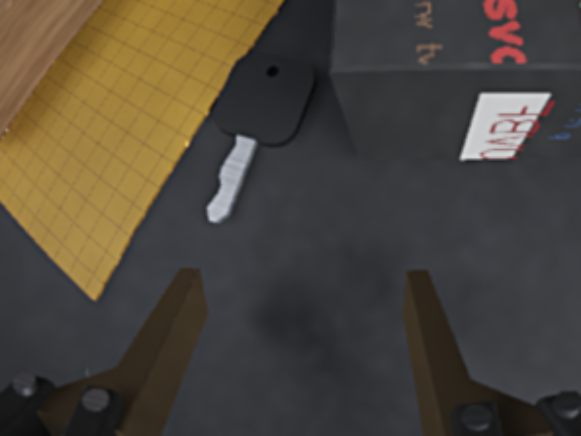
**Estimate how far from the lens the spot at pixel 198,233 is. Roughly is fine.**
I'd estimate 13 cm.

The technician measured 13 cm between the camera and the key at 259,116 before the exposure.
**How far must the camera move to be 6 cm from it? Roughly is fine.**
That would be 7 cm.

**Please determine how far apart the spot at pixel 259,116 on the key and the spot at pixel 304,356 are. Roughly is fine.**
It comes to 7 cm.

